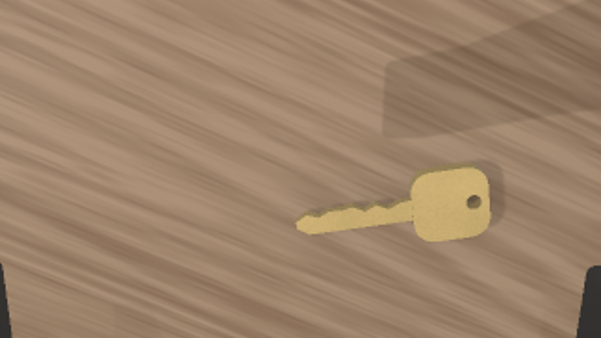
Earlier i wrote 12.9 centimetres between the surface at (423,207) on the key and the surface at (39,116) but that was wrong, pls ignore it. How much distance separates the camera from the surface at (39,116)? ~19.8 centimetres.
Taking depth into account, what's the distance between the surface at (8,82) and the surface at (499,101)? ~12.1 centimetres.
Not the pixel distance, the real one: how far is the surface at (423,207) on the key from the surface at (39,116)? ~9.9 centimetres.
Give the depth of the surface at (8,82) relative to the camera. ~19.4 centimetres.
